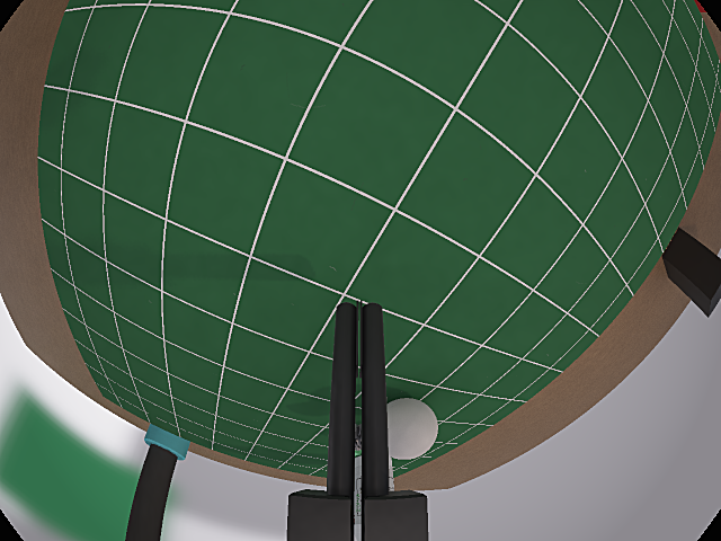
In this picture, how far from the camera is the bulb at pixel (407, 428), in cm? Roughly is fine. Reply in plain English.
18 centimetres.
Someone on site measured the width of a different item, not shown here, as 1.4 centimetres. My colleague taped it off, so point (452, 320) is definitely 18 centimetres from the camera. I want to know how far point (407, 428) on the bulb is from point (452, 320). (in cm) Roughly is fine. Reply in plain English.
I get 10 centimetres.
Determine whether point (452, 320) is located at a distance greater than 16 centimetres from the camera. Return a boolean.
True
